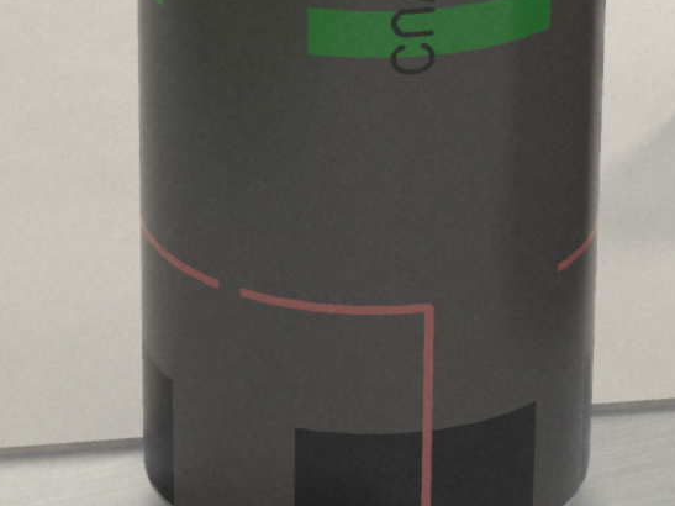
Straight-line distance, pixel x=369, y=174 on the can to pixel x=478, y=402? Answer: About 0.045 metres.
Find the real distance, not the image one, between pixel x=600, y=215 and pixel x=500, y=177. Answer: 0.151 metres
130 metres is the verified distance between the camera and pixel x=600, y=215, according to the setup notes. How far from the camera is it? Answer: I think there's been a mix-up: it looks like 0.86 metres, not 130 metres.
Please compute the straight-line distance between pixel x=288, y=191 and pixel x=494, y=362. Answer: About 0.045 metres.
